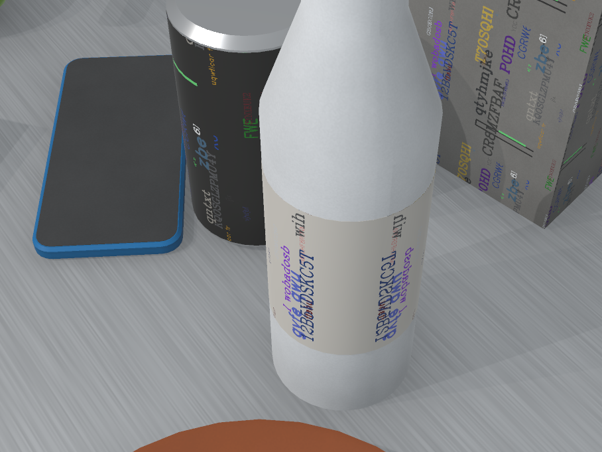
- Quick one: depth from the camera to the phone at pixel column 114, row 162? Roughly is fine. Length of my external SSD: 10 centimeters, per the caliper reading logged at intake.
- 48 centimeters
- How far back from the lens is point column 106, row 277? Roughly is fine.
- 44 centimeters
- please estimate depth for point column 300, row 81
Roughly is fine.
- 28 centimeters
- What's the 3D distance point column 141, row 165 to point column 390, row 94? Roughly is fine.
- 22 centimeters
